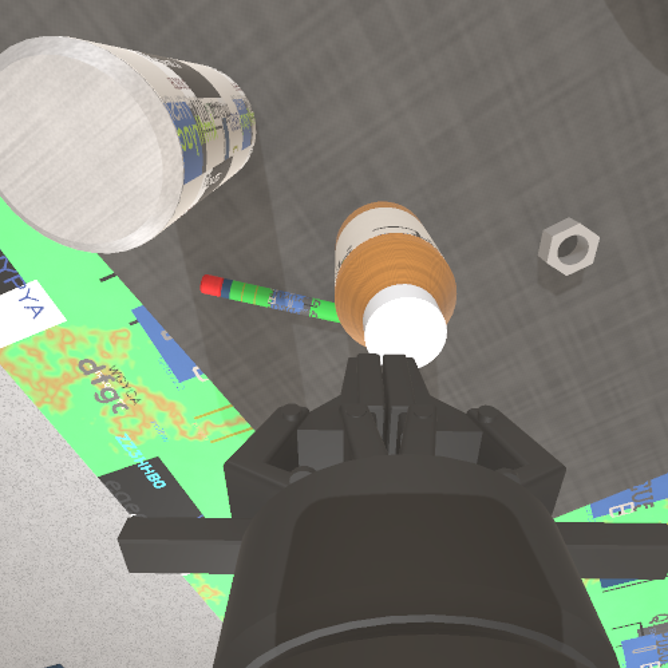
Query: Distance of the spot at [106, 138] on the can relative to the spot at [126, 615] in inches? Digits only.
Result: 90.4
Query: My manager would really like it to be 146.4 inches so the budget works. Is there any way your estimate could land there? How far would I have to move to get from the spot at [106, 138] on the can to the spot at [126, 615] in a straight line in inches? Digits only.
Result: 90.4
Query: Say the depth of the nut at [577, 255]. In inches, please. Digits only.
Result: 10.3
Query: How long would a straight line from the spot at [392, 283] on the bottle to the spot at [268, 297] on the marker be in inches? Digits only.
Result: 4.4
